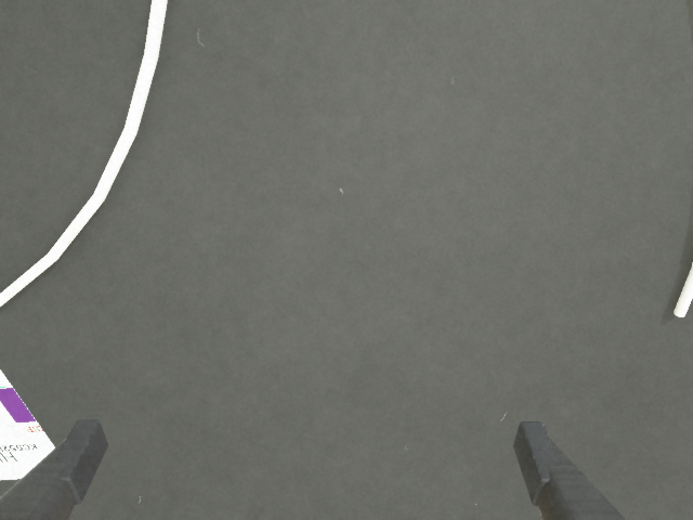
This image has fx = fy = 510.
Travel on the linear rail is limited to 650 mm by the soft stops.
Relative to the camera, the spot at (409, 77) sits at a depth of 170 mm.
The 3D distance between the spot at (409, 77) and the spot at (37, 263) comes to 167 mm.
